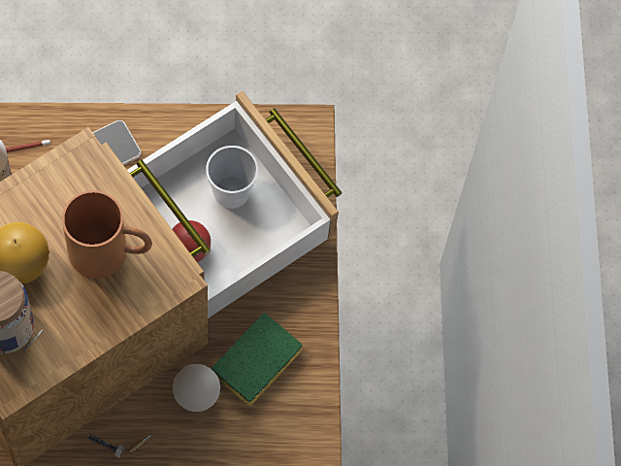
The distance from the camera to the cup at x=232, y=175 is 2.76 m.
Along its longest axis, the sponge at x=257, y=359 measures 0.12 m.
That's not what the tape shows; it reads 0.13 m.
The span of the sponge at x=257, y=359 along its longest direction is 0.13 m.
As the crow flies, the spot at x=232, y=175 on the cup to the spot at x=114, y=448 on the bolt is 0.49 m.
